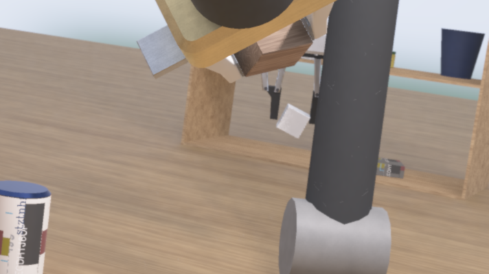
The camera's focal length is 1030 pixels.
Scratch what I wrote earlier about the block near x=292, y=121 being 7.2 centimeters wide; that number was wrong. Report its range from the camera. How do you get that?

Actual size ≈ 3.3 cm
Edges: (281, 115), (304, 127)
Size in pixels = √((304 − 281)² + (127 − 115)²) = 26 px
Distance = focal length × actual size / size in pixels = 1030 × 3.3 / 26 = 130.7 cm
